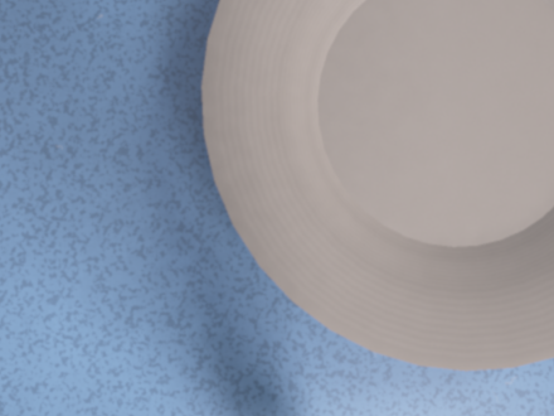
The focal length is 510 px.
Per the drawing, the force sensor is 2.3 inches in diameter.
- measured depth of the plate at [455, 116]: 6 inches
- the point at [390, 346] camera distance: 5.6 inches
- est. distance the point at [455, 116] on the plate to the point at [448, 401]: 3.4 inches
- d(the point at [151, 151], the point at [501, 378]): 5 inches
